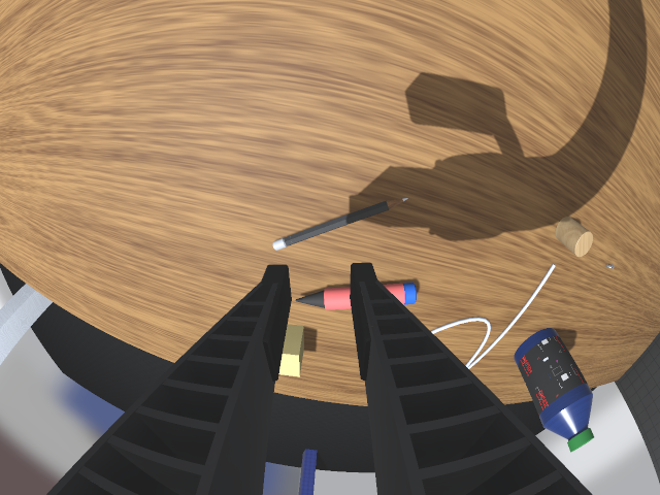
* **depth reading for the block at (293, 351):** 21.1cm
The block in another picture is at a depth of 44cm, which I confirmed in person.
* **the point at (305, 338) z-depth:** 24.7cm
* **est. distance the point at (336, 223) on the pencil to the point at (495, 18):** 18.6cm
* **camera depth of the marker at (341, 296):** 19.9cm
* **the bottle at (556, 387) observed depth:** 17.7cm
